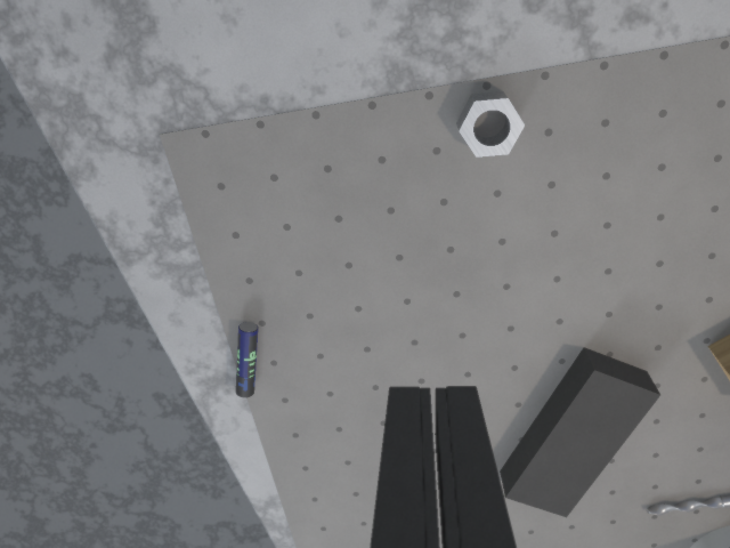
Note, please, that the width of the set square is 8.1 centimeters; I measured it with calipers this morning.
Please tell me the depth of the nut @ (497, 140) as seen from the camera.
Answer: Estimated at 31.3 centimeters.
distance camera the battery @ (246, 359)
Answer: Maybe 37.1 centimeters.
